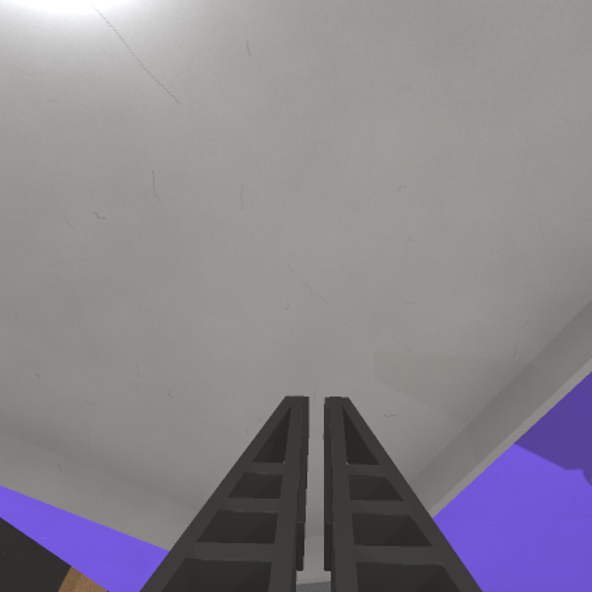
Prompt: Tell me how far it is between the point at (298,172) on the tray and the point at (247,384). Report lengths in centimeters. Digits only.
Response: 7.5

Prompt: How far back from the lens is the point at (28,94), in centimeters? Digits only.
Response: 12.8

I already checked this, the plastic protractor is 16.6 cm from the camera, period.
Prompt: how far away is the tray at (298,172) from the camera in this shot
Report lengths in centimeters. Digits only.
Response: 13.1

